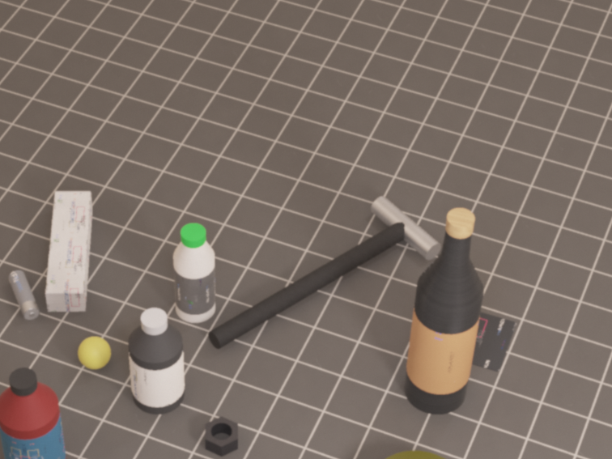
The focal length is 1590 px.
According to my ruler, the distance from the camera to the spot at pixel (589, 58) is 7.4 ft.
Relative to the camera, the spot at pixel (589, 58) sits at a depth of 7.4 ft.
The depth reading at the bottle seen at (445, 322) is 5.6 ft.
